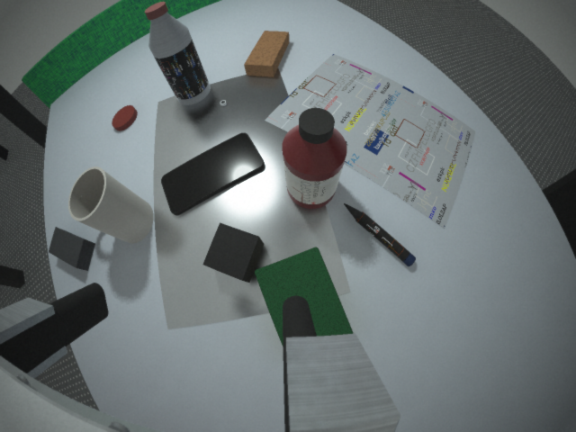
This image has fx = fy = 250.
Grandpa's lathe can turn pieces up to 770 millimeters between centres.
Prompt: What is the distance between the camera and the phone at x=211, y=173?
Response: 323 millimeters

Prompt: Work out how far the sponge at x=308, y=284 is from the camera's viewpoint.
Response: 253 millimeters

